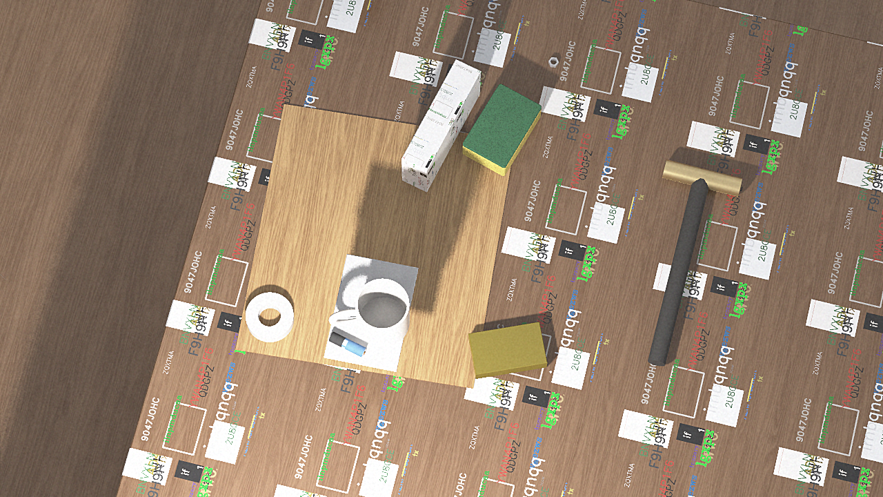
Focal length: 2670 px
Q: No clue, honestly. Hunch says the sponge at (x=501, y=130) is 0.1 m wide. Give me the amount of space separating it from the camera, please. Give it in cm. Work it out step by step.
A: True size ≈ 7.4 cm
Edge pixels: (479, 116), (524, 143)
Size in the image = √((524 - 479)² + (143 - 116)²) = 52 px
Distance from the camera = focal length · true size / size in the image = 2670 · 7.4 / 52 = 380.0 cm
